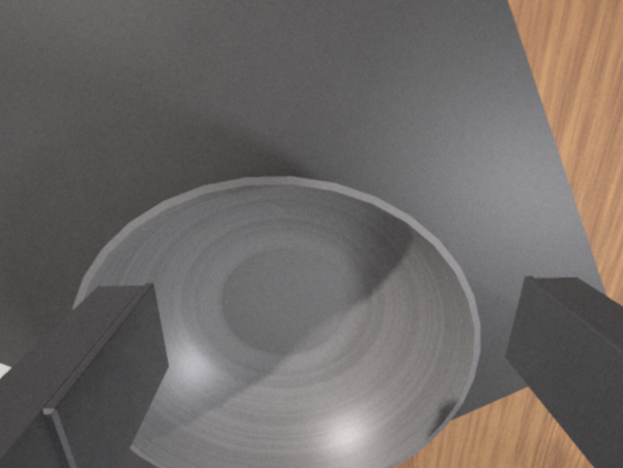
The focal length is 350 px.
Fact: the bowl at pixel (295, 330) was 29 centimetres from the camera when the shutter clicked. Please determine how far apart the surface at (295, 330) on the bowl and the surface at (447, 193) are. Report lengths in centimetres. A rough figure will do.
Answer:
16
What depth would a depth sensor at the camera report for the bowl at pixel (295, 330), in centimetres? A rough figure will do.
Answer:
29
